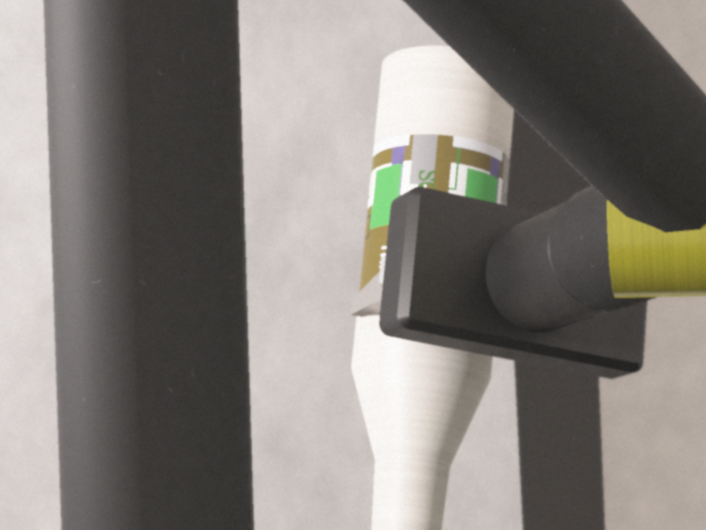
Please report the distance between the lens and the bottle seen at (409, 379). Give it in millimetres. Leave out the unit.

819

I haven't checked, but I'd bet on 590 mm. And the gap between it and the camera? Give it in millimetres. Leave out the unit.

819

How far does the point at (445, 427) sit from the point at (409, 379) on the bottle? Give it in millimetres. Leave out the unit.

26

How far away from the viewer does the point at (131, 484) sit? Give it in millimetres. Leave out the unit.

443

